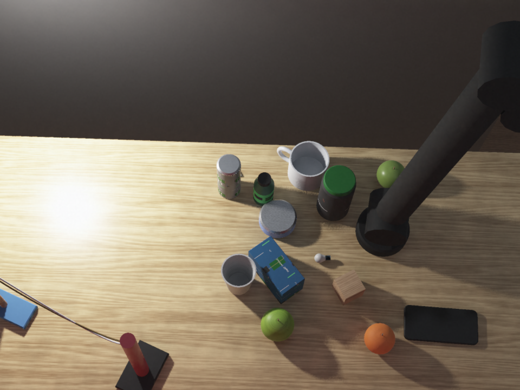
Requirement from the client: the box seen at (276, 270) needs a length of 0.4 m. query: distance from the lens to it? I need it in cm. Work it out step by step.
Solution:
Actual span: about 13.2 cm
Edges: (257, 245), (294, 294)
Span in the image = sqrt((294 - 257)^2 + (294 - 245)^2) = 61 px
Focal length: about 820 px
Depth = focal length * actual span / span in the image = 820 * 13.2 / 61 = 177.4 cm
